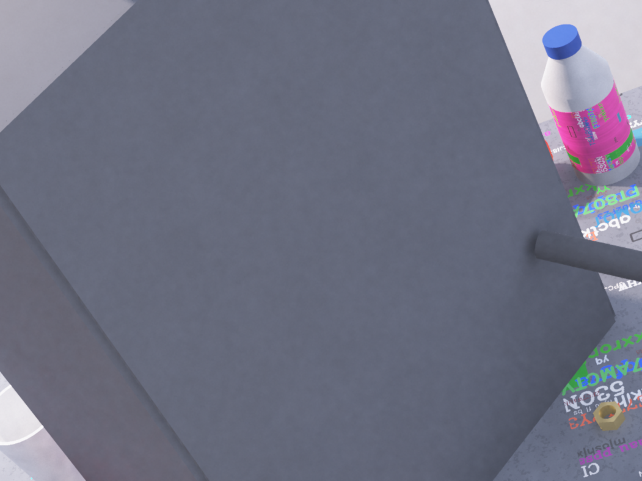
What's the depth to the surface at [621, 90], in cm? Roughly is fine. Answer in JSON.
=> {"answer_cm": 184}
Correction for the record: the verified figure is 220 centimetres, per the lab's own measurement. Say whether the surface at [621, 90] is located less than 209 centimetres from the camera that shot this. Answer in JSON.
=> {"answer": false}
